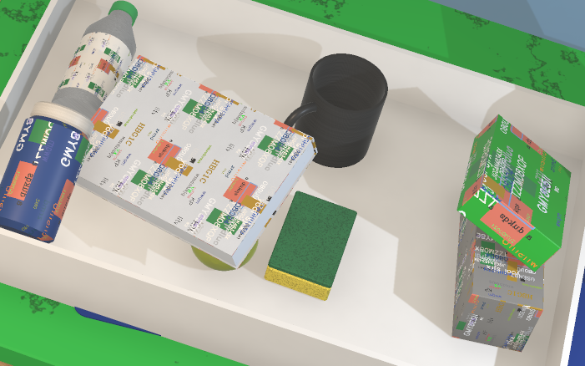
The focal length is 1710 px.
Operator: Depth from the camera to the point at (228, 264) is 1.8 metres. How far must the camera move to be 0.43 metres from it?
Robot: That comes to 1.37 metres.
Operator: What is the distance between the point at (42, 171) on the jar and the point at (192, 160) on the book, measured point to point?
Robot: Straight line: 0.16 metres.
